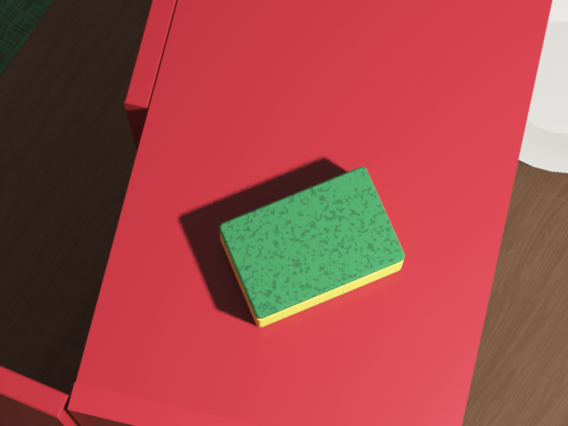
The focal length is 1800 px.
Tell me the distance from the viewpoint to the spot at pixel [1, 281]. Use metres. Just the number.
1.651
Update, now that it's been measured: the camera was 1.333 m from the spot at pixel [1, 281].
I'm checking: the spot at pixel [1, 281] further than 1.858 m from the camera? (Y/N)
N
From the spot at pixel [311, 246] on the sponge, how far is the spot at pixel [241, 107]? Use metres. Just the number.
0.082
